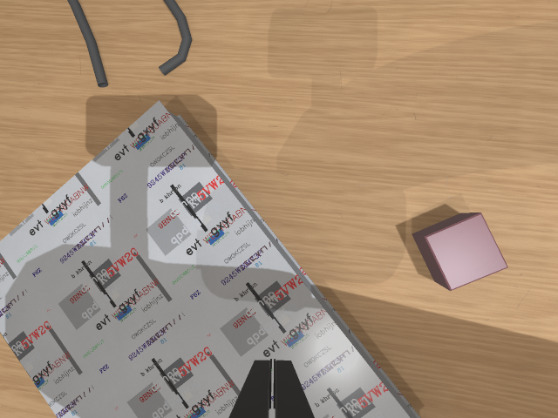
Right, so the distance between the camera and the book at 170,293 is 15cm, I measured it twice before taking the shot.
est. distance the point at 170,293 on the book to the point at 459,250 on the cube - 11cm
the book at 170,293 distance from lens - 15cm
